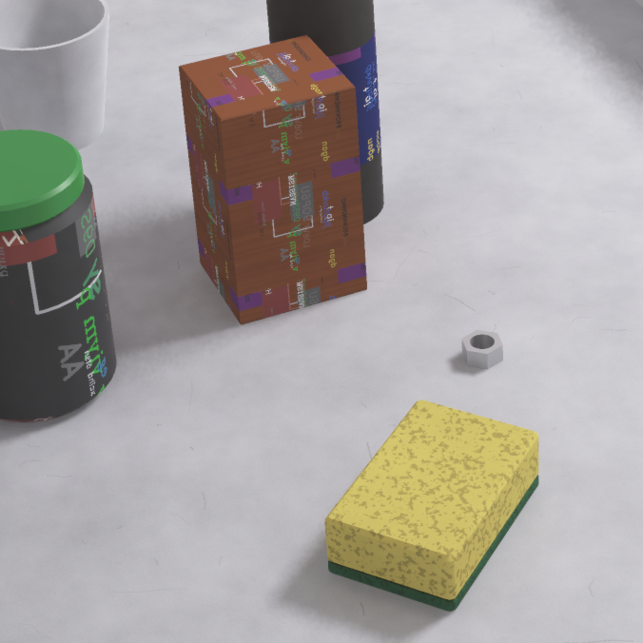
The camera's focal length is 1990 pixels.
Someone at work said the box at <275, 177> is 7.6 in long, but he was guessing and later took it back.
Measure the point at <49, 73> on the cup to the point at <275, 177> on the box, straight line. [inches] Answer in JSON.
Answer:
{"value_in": 9}
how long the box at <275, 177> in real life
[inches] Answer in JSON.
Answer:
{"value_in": 5.7}
